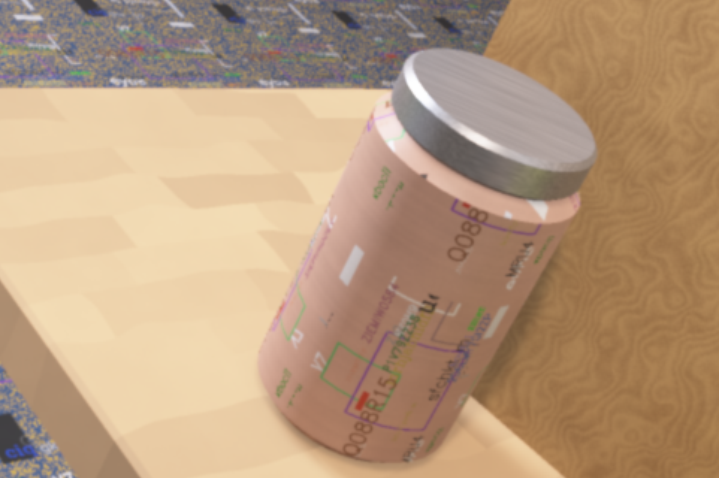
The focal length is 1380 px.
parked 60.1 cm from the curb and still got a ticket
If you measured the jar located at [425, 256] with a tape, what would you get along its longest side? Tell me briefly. 14.5 cm or so.
